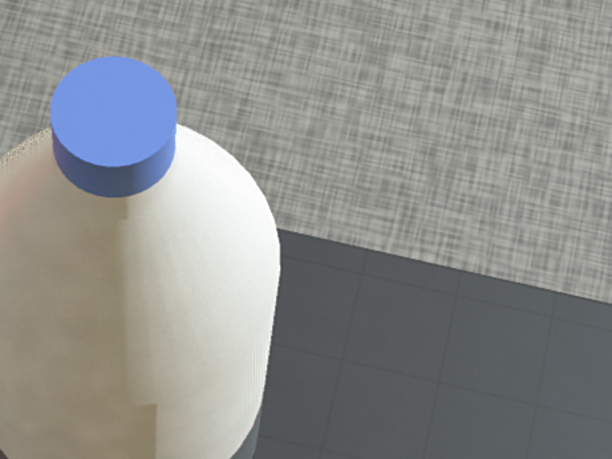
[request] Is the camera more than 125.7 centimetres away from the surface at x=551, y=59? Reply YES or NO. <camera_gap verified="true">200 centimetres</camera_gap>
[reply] YES
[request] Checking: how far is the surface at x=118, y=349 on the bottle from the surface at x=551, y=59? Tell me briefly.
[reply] 150.1 centimetres
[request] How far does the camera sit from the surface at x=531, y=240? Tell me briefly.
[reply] 191.2 centimetres.
